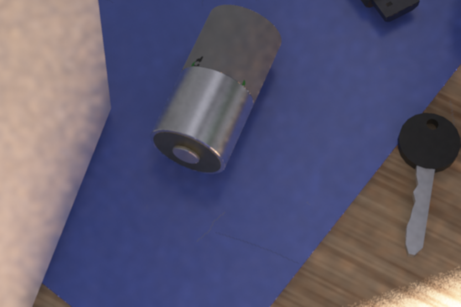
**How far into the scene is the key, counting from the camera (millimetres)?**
388mm.

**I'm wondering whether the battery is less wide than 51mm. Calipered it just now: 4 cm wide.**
Yes.

